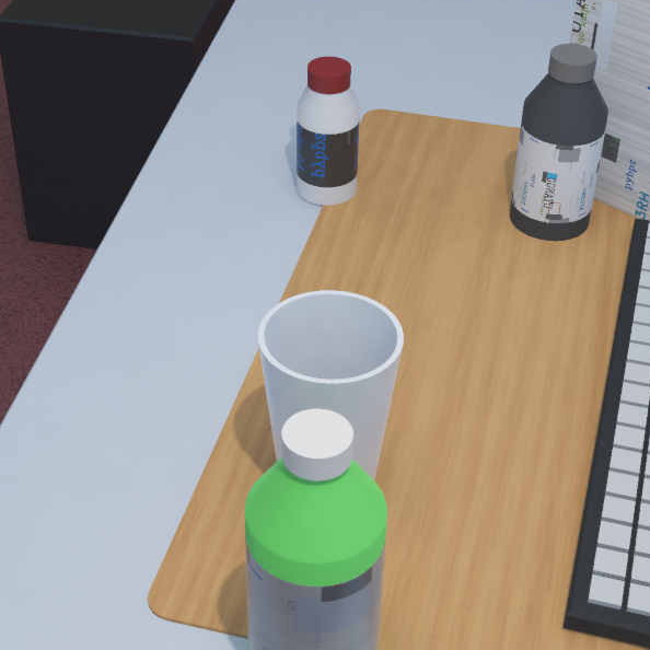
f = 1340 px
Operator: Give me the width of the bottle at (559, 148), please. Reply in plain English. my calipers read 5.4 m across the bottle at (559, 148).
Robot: 5.4 m can't be right. It looks like about 5.4 cm.
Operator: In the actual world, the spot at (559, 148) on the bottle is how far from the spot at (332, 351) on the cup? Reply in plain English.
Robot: 25.5 cm
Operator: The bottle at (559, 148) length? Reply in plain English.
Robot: 13.6 cm or so.
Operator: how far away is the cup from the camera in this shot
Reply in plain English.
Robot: Close to 72.3 cm.
